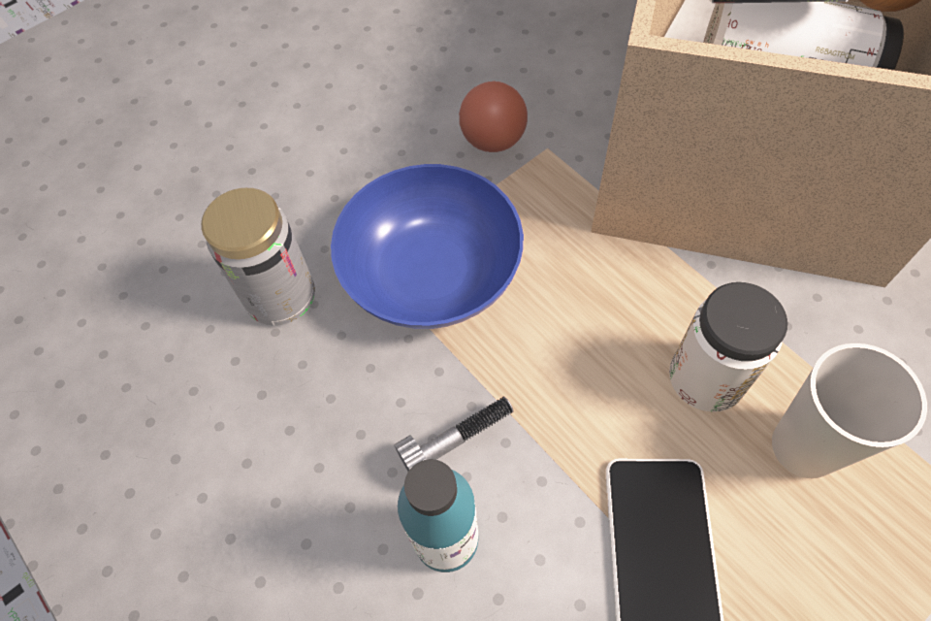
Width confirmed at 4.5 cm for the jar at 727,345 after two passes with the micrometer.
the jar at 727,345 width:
4.5 cm
